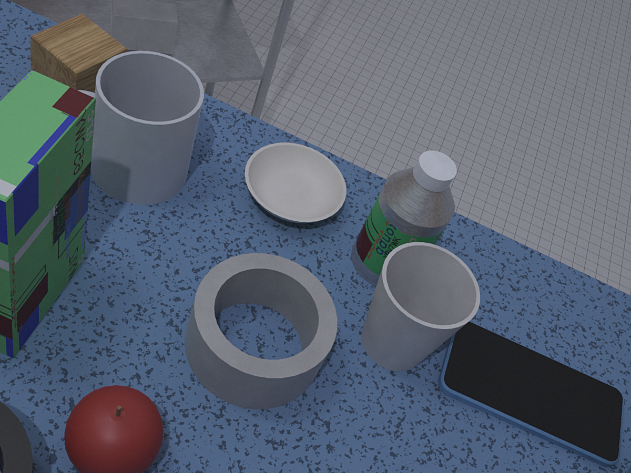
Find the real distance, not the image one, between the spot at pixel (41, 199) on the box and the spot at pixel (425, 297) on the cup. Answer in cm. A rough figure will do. approximately 30 cm
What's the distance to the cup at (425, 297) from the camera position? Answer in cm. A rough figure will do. approximately 63 cm
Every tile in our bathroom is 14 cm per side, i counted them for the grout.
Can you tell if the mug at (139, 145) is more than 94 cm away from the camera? no
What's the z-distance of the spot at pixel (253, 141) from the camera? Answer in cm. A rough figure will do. approximately 73 cm
